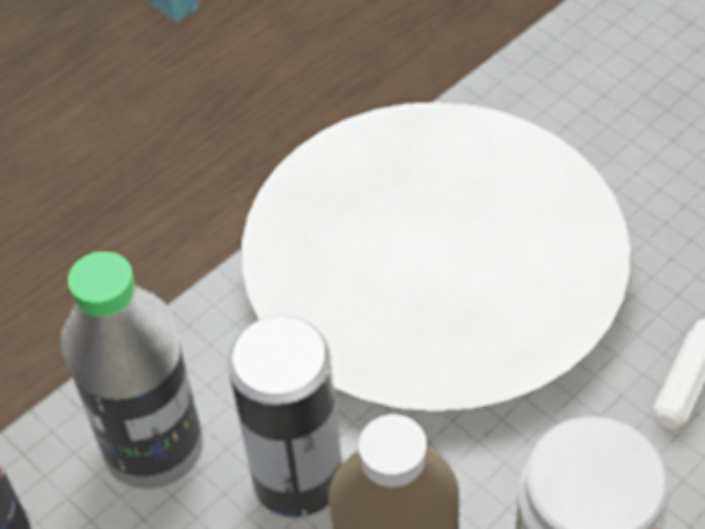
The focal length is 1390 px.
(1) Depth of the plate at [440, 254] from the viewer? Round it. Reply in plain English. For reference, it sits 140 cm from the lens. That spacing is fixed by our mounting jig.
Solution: Along the camera's viewing axis, the plate at [440, 254] is 140 cm out.
